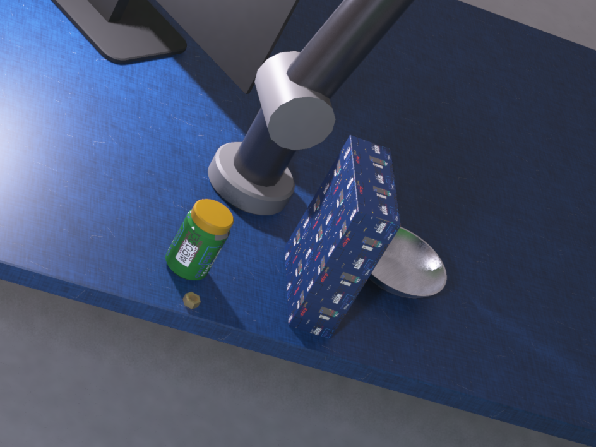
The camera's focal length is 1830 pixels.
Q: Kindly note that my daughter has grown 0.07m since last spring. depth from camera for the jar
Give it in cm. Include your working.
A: True span ≈ 11.1 cm
Edge pixels: (179, 277), (219, 203)
Span in pixels = √((219 − 179)² + (277 − 203)²) = 84 px
Depth = focal length × true span ÷ span in pixels = 1830 × 11.1 ÷ 84 = 241.8 cm
